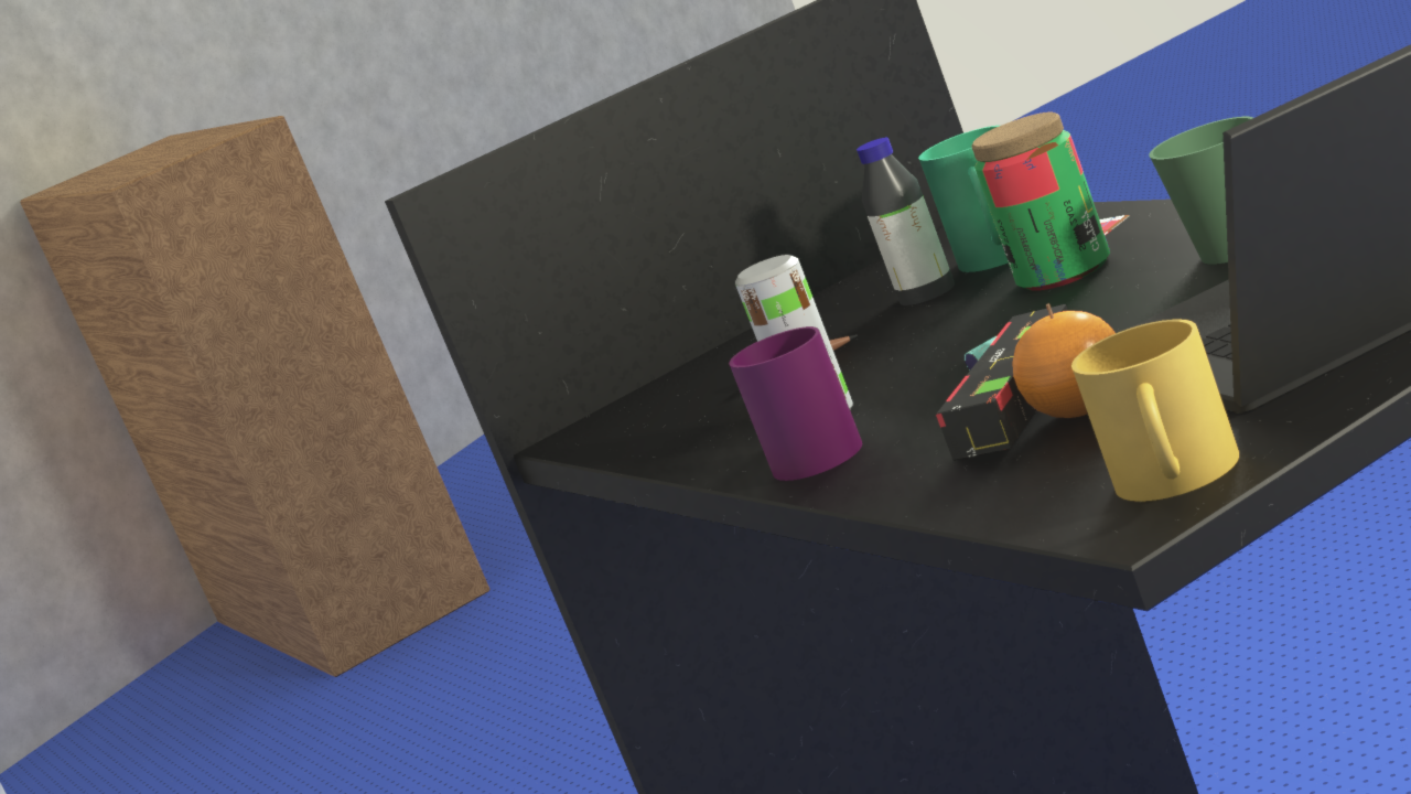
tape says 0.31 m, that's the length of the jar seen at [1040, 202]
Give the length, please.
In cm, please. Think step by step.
Real size = 31.0 cm, as given
No estimate is needed, so the answer is 31.0 cm.
